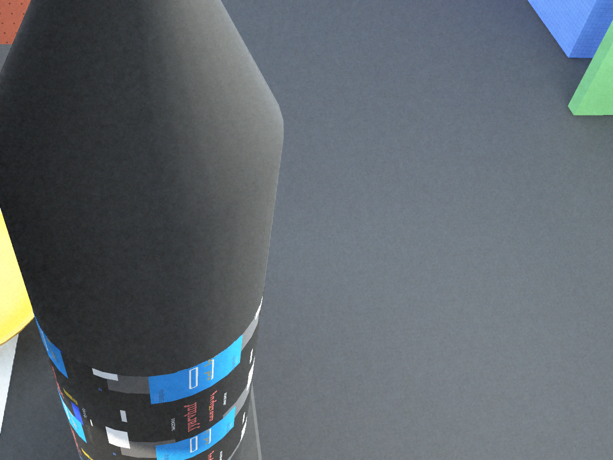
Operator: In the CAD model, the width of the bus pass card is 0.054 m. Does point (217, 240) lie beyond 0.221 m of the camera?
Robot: Nope
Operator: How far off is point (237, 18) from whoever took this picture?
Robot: 1.897 m
